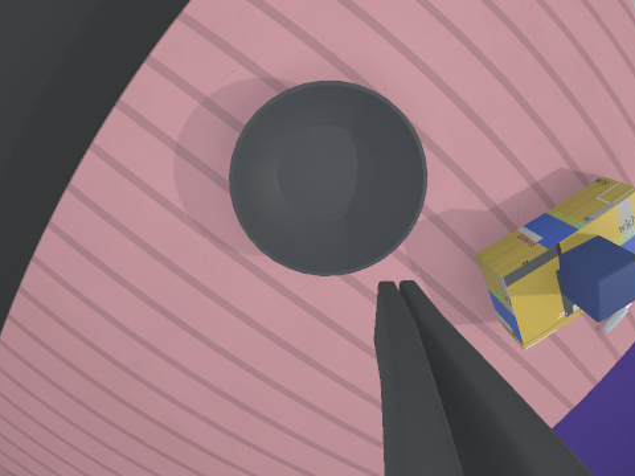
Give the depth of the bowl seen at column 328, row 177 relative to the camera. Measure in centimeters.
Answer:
30.5 centimeters from the camera.
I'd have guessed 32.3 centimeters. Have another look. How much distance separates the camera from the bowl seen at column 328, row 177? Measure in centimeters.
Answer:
Approximately 30.5 centimeters.
